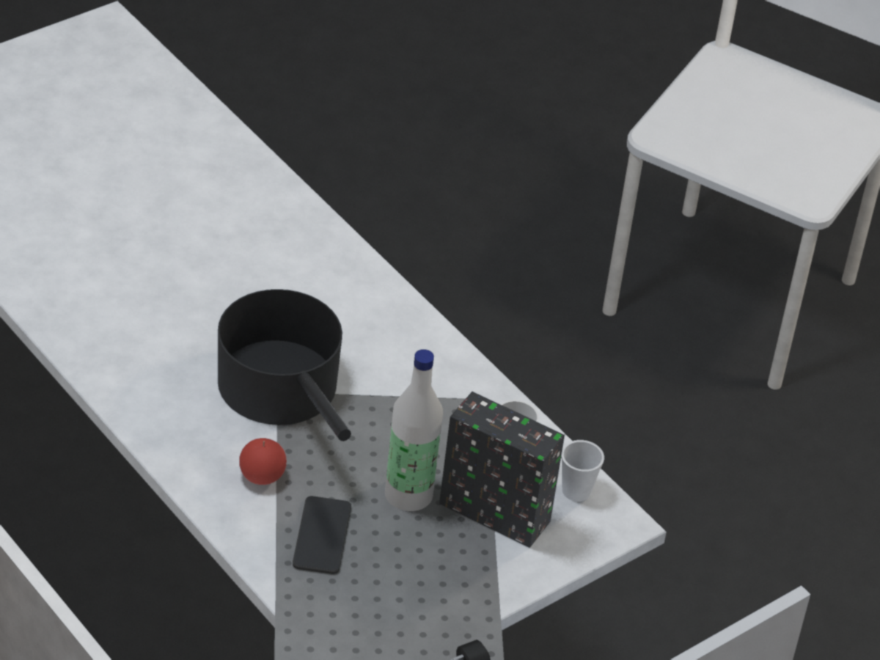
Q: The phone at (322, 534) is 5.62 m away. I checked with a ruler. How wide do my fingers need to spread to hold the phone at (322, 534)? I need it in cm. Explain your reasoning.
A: Depth: about 562.0 cm, as given
Edge pixels: (299, 530), (344, 539)
Apparent size = sqrt((344 - 299)^2 + (539 - 530)^2) = 46 px
Focal length: about 2720 px
True size = depth * apparent size / focal length = 562.0 * 46 / 2720 = 9.5 cm
